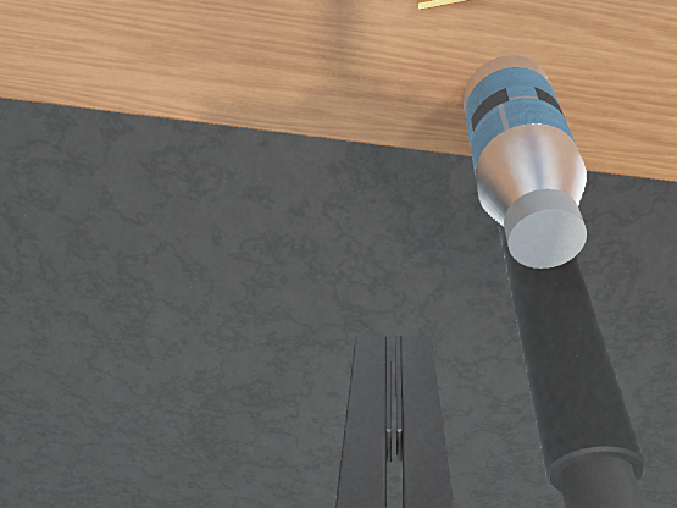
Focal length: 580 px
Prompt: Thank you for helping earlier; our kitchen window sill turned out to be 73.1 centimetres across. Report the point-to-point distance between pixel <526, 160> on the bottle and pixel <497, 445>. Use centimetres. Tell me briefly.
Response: Around 170 centimetres, point to point.

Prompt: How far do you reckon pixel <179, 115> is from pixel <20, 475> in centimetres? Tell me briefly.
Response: Somewhere around 215.6 centimetres.

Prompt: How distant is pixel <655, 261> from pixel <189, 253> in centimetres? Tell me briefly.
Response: Straight line: 103.1 centimetres.

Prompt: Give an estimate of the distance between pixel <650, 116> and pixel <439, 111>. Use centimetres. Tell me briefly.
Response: Roughly 11.7 centimetres in a straight line.

